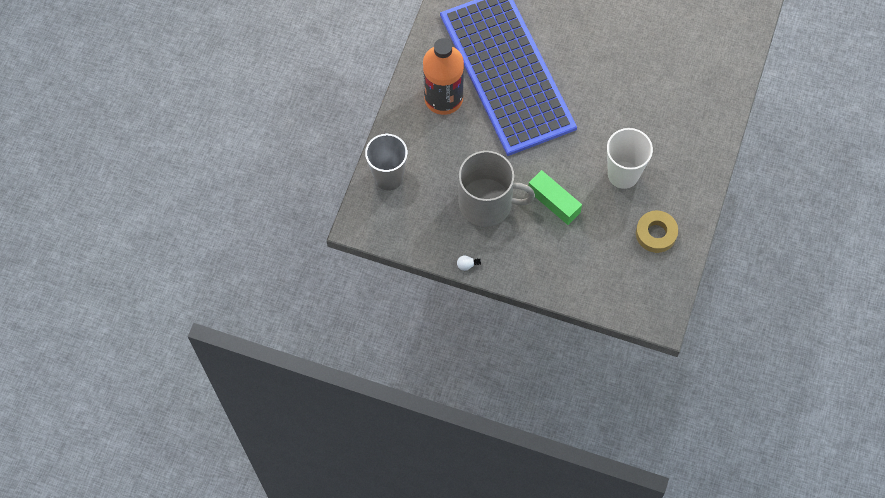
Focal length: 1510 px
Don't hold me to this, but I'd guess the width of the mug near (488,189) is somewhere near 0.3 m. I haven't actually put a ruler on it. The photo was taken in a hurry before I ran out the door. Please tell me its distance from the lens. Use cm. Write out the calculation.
Real size ≈ 10.6 cm
Edges: (459, 206), (513, 170)
Size in pixels = √((513 − 459)² + (206 − 170)²) = 65 px
Distance = focal length × real size / size in pixels = 1510 × 10.6 / 65 = 246.2 cm
